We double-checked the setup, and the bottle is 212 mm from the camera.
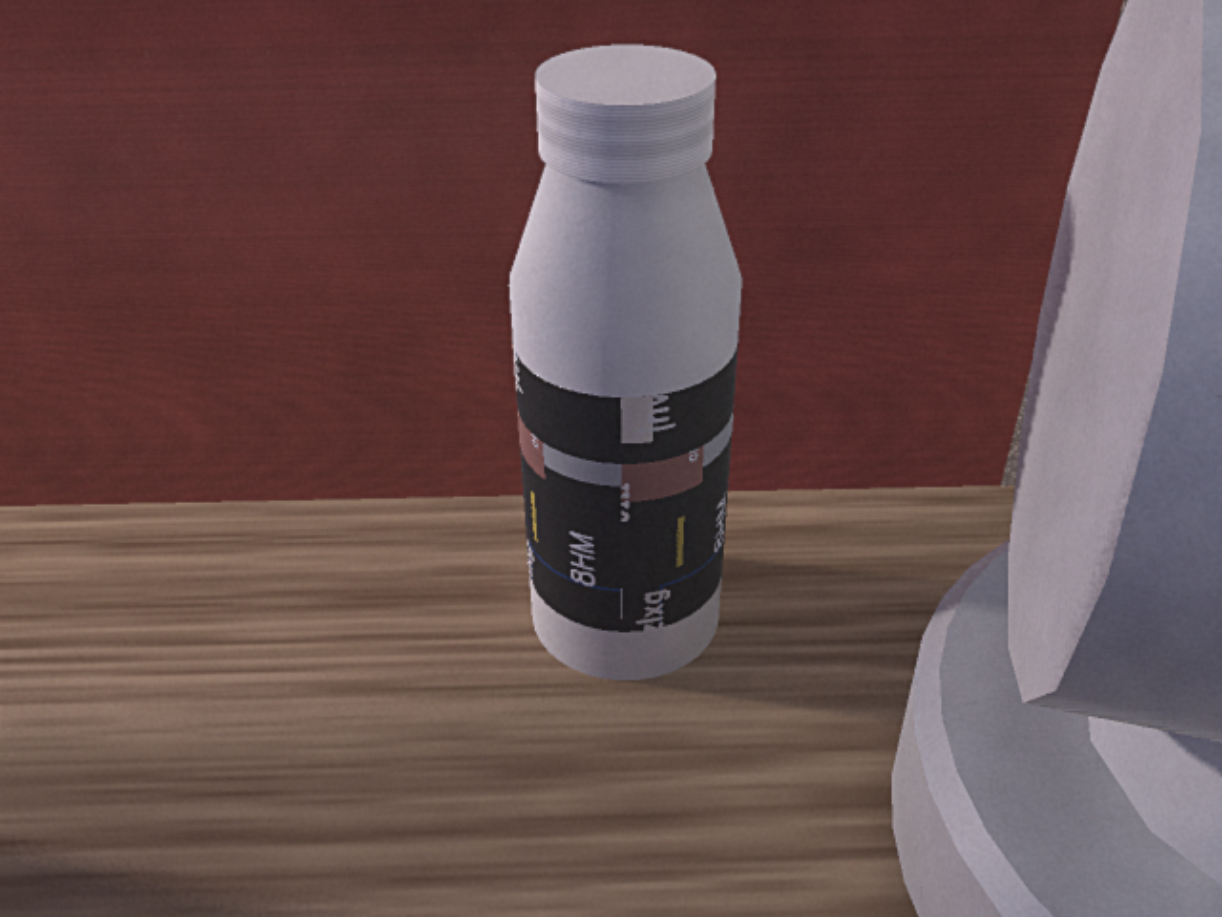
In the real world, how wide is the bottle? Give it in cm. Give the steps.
Depth = 21.2 cm, as given
Edges: (514, 362), (736, 362)
Size in the image = 736 - 514 = 222 px
Focal length: about 1140 px
Real size = depth * size in the image / focal length = 21.2 * 222 / 1140 = 4.1 cm
